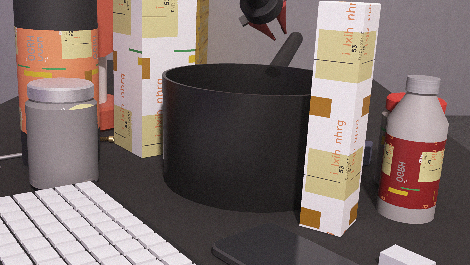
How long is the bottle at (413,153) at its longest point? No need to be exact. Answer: around 5 in
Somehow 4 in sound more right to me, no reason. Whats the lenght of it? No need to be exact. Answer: around 5 in
